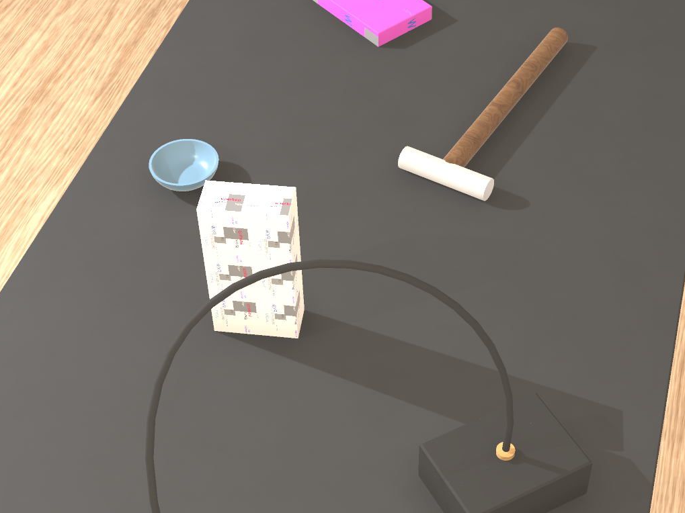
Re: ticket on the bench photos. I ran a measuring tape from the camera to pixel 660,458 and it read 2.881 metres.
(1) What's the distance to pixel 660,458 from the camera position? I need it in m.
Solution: I'll go with the given 2.881 metres.
